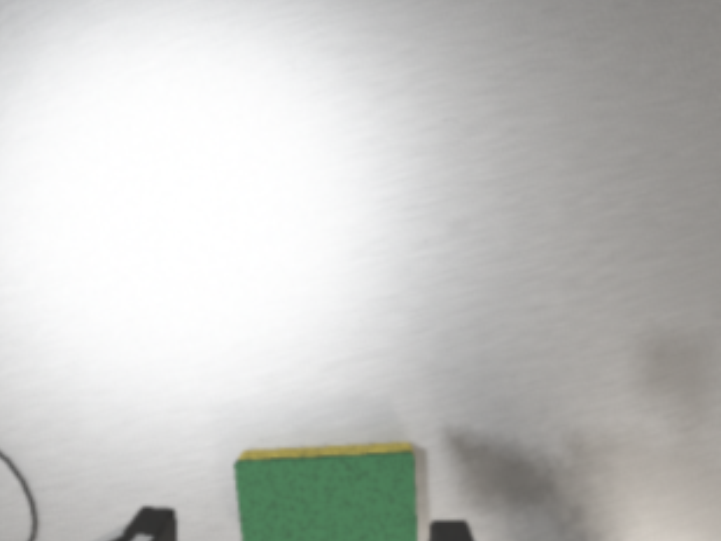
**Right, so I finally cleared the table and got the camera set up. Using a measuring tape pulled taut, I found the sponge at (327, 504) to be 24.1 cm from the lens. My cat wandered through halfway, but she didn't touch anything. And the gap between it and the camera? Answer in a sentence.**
The camera depth at the sponge at (327, 504) is 24.1 cm.

